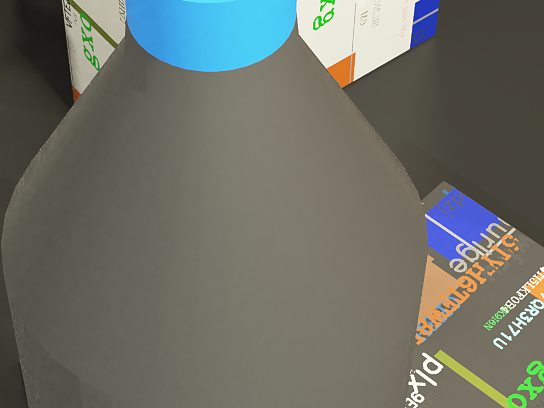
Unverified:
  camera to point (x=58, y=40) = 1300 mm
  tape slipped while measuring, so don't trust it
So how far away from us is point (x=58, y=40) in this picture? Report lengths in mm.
692 mm

